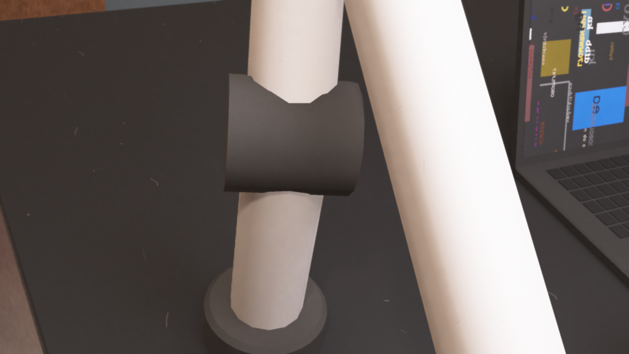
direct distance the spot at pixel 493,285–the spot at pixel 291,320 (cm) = 23
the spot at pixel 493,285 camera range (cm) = 26
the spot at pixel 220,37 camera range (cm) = 88
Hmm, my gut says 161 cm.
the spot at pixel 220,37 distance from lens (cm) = 88
